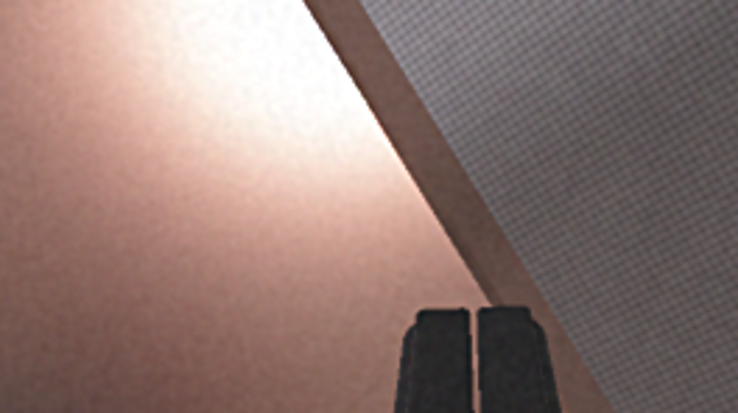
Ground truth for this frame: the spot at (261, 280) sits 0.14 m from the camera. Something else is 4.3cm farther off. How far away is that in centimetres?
18.3cm
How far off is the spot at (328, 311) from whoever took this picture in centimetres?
13.6cm
